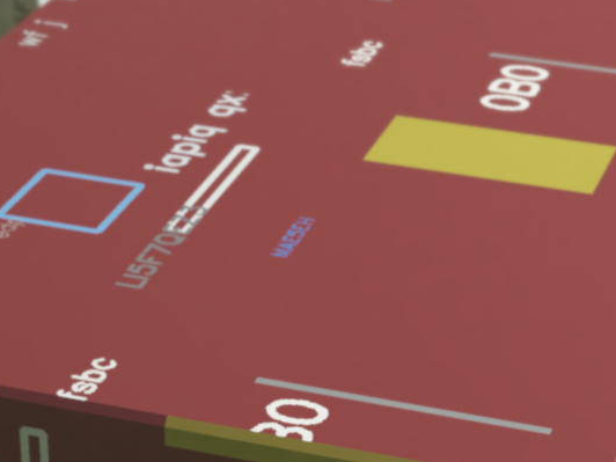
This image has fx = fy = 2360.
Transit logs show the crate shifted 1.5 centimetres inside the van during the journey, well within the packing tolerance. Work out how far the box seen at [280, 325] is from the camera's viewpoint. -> The box seen at [280, 325] sits about 24.1 centimetres away.
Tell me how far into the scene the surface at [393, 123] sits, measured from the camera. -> The depth is 28.6 centimetres.
